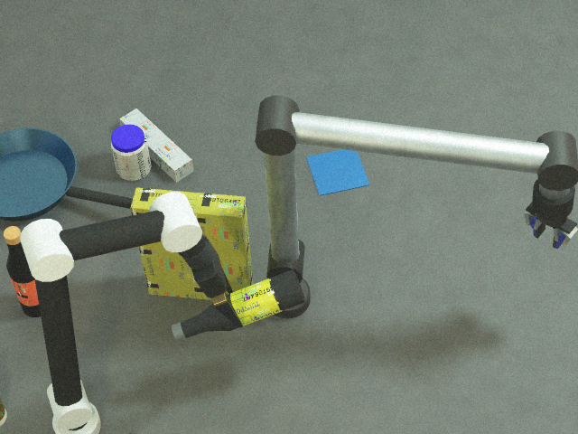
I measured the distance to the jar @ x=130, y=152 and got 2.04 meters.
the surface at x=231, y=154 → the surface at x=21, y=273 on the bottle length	0.48 meters
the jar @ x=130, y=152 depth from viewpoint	2.04 meters
